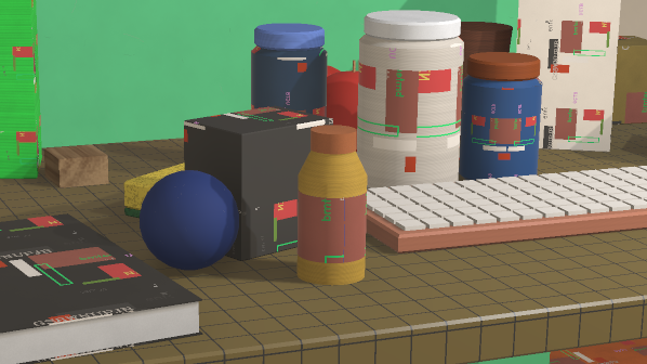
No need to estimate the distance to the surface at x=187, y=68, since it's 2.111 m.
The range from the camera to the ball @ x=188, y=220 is 1.181 m.
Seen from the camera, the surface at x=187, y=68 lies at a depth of 2.111 m.
